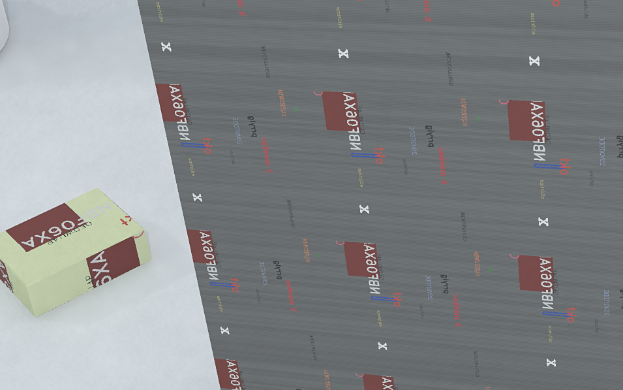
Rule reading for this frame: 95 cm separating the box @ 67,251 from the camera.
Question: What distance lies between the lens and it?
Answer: 95 cm.

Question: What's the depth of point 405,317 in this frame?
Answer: 72 cm.

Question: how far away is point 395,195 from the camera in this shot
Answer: 68.1 cm.

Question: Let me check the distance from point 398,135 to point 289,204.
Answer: 6.8 cm.

